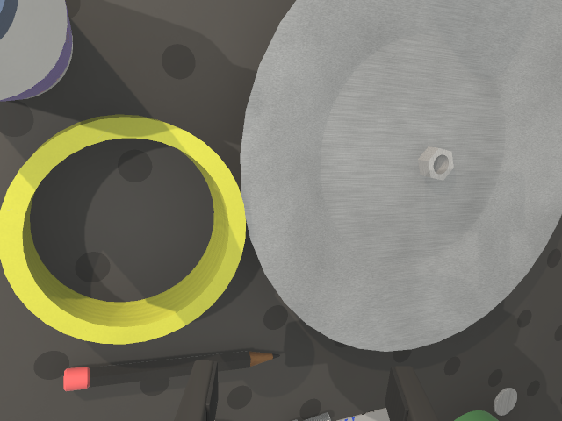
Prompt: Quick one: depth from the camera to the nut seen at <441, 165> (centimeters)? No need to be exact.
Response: 25

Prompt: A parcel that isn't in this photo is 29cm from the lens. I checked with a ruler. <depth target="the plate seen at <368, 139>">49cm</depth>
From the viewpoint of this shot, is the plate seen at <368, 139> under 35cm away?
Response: Nope.

